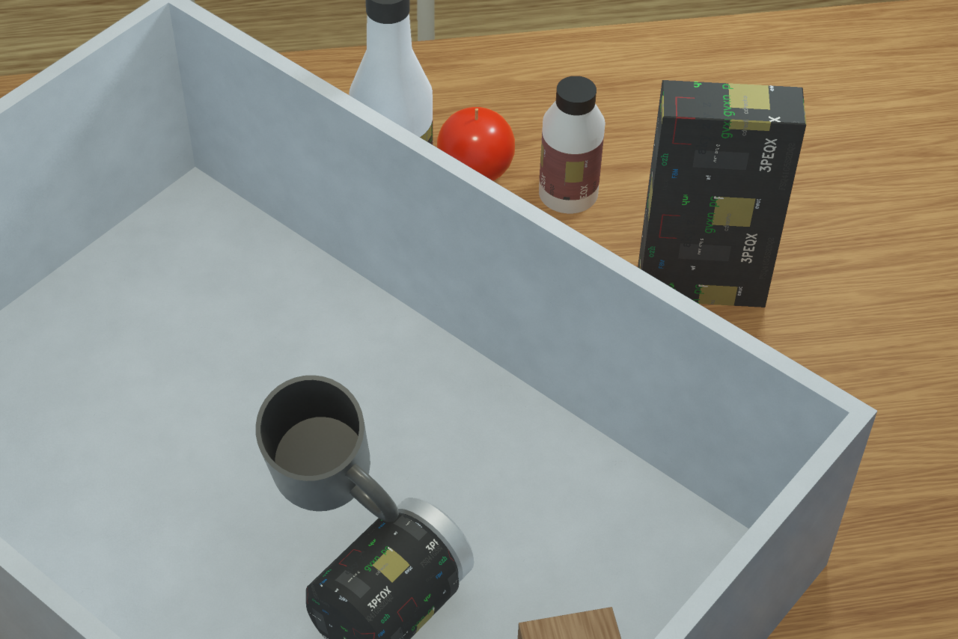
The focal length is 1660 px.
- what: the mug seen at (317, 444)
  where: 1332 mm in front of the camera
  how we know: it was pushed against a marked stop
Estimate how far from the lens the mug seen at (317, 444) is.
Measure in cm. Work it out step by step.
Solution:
Depth ~ 133.2 cm (given)
So the depth is 133.2 cm.
